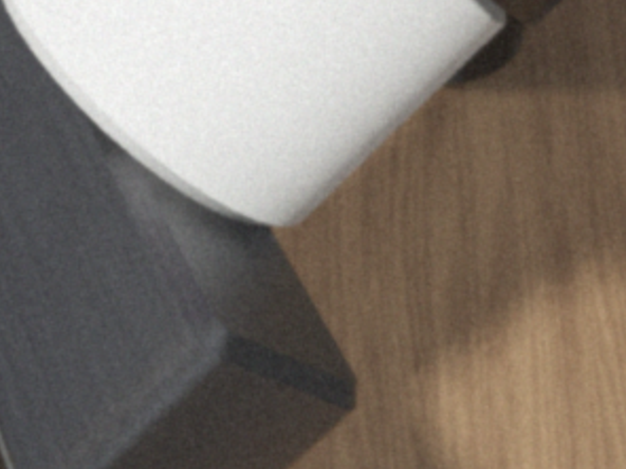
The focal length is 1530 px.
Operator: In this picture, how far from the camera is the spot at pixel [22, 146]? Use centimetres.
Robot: That's 23.6 centimeters.
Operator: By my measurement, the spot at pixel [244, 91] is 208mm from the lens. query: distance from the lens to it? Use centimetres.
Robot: 20.8 centimeters.
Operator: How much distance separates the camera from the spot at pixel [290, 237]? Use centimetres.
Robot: The depth is 57.1 centimeters.
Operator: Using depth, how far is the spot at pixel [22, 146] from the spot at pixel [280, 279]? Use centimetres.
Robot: I get 4.3 centimeters.
